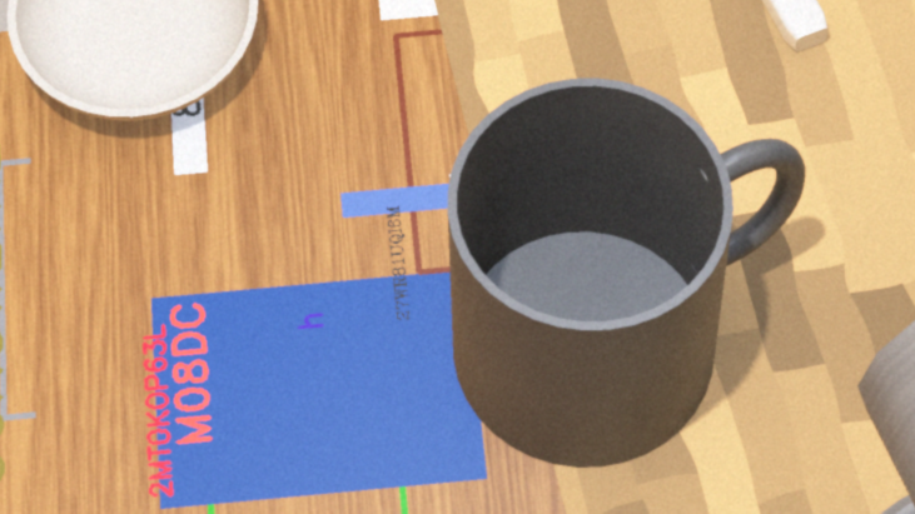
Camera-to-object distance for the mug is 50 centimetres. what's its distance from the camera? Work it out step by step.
Depth ≈ 50.0 cm (given)
So the depth is 50.0 cm.
